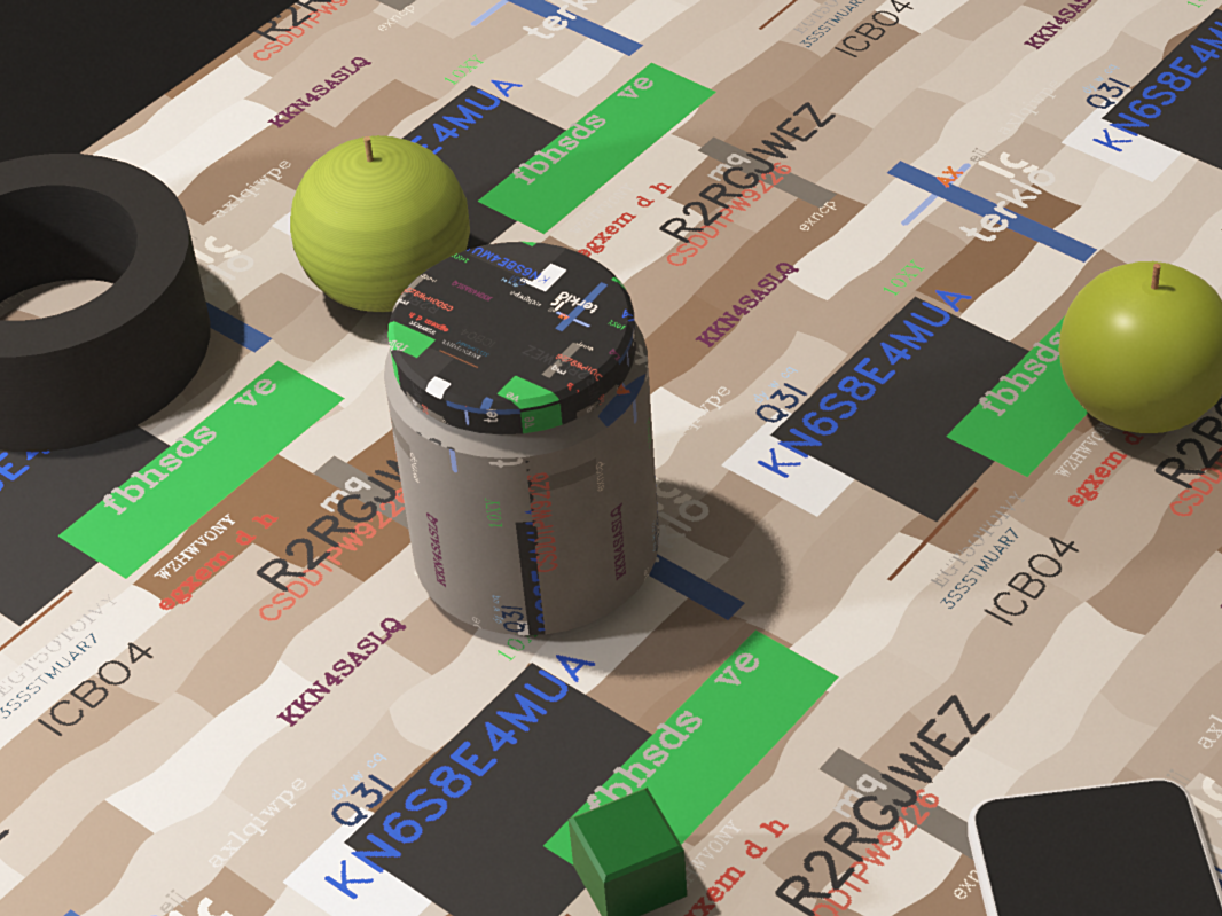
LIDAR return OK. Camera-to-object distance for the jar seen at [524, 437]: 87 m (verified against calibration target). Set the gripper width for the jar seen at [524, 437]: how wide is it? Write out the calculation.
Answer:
87 m can't be right, so I'll go by the picture.
Depth ≈ 86.5 cm
Edges: (397, 459), (651, 417)
Apparent span = sqrt((651 - 397)^2 + (459 - 417)^2) = 257 px
Focal length ≈ 2650 px
Actual span = depth * apparent span / focal length = 86.5 * 257 / 2650 = 8.4 cm
